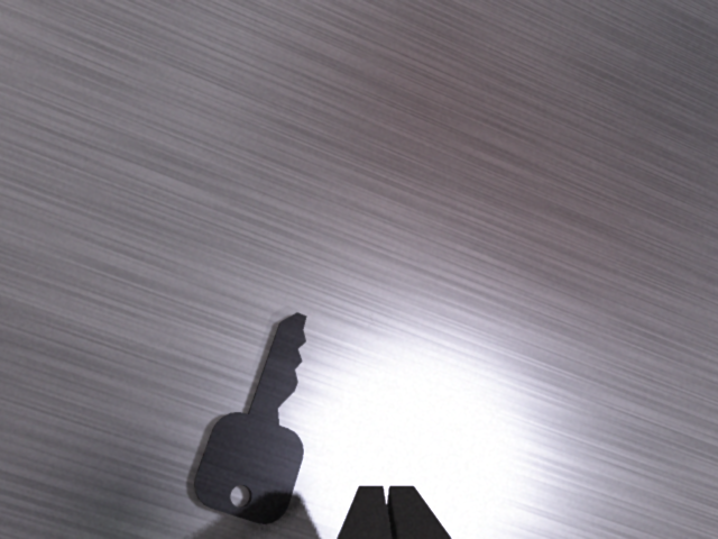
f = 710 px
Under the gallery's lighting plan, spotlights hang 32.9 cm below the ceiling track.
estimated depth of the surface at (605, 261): 17.5 cm
